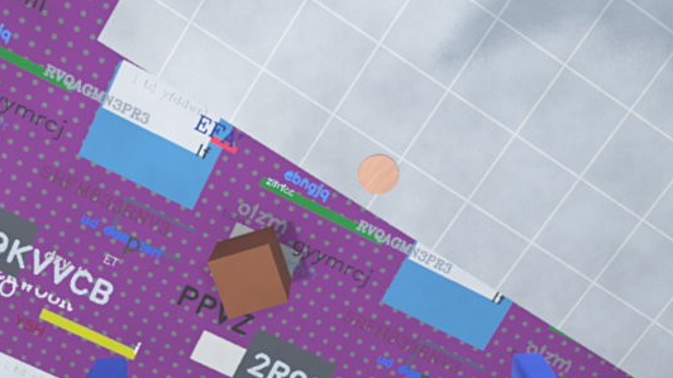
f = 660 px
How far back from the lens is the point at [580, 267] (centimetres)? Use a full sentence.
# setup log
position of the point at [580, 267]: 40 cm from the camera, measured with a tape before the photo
The camera sees the point at [580, 267] at a depth of 40cm.
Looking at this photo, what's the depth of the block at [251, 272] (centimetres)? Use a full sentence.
Along the camera's viewing axis, the block at [251, 272] is 36.1cm out.
